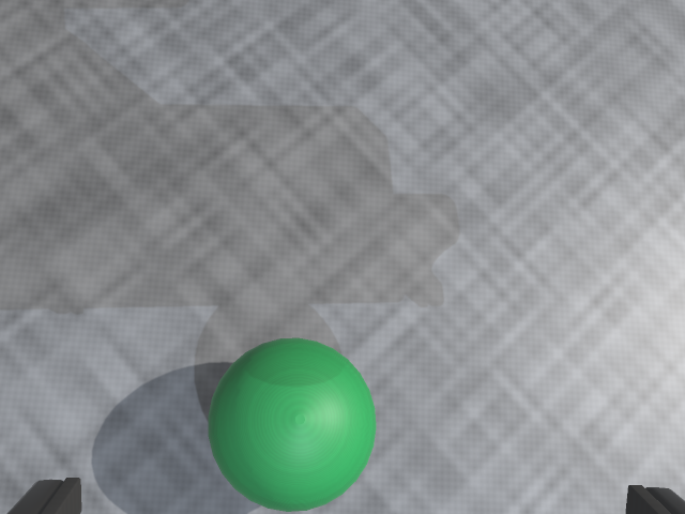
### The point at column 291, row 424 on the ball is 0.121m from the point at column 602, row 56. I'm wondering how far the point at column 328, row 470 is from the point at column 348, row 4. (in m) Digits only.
0.108

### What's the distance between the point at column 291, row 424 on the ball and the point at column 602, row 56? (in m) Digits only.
0.121

